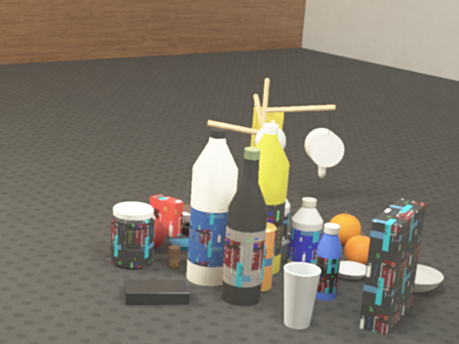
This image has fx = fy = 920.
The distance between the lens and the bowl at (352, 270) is 1.98 m.
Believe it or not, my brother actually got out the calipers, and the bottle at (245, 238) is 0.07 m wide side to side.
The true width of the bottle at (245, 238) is 0.07 m.
